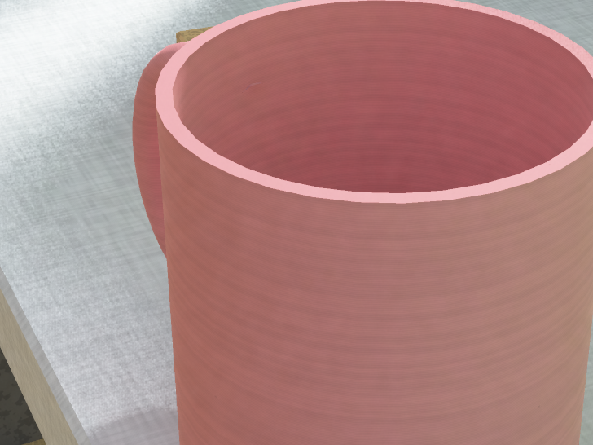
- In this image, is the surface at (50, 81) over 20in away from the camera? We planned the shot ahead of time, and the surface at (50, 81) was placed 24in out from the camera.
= Yes
